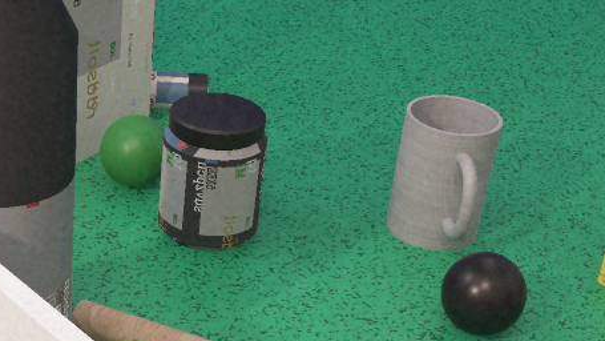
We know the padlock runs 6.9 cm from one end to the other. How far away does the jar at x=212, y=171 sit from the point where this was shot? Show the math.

True size ≈ 11.3 cm
Edges: (205, 249), (219, 94)
Size in pixels = sqrt((219 - 205)^2 + (249 - 94)^2) = 156 px
Focal length ≈ 1250 px
Distance from the camera = focal length * true size / size in pixels = 1250 * 11.3 / 156 = 90.5 cm
